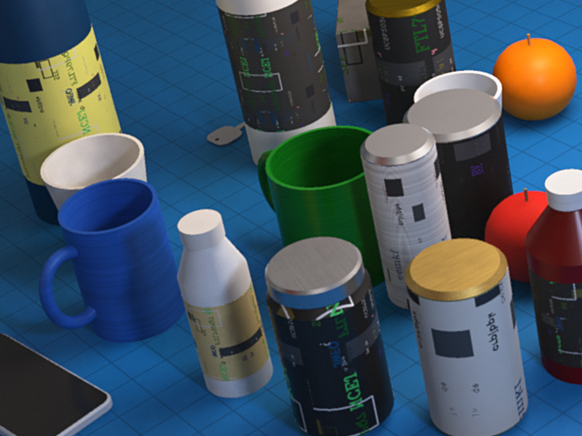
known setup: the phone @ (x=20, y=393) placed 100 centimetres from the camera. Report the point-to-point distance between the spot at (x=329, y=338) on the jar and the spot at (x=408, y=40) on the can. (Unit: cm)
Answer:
It comes to 30 centimetres.
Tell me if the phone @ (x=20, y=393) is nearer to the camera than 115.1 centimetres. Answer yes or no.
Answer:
Yes.
